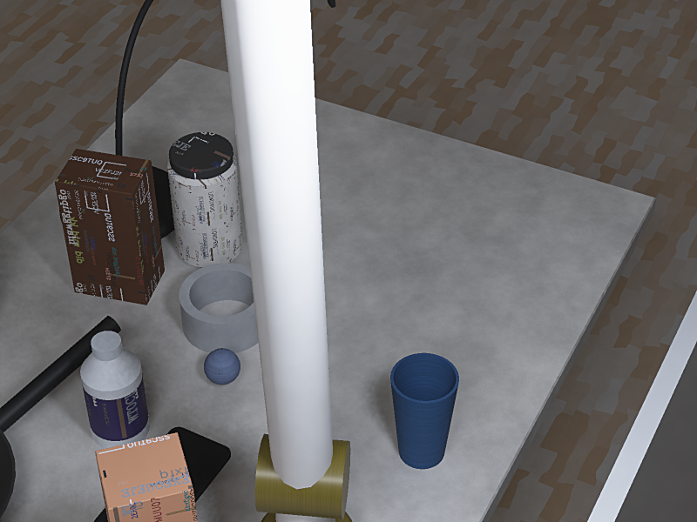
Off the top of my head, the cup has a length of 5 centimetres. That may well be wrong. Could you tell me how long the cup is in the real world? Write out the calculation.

Depth ≈ 148.7 cm
Edges: (424, 353), (424, 468)
Size in the image = 468 - 353 = 115 px
Focal length ≈ 1460 px
Actual size = depth · size in the image / focal length = 148.7 · 115 / 1460 = 11.7 cm
